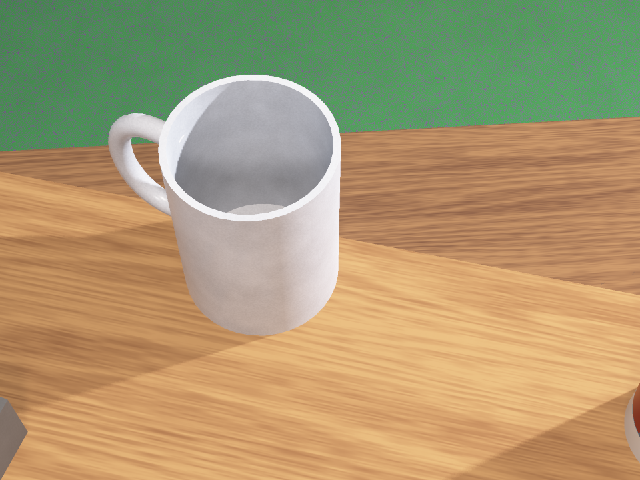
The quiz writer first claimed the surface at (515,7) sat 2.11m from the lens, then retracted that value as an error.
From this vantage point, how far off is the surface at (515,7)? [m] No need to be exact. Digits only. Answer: 1.65
